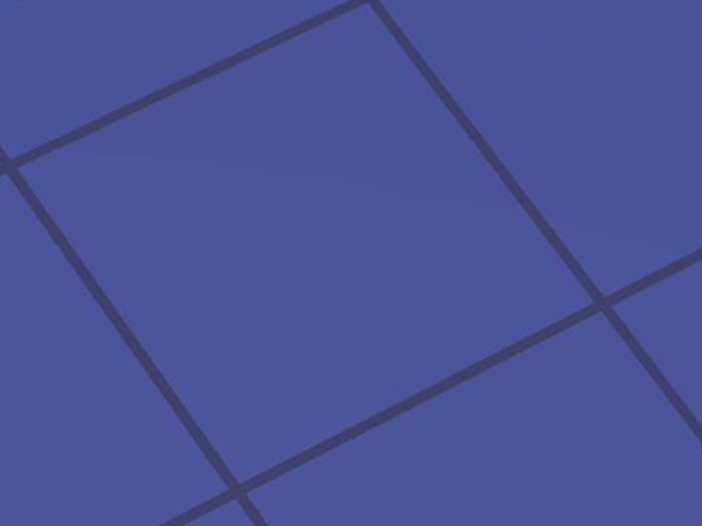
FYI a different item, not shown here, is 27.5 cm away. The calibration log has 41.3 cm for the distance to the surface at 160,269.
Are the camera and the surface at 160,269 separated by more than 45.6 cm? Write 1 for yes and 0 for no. 0
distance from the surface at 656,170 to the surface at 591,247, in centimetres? 1.1
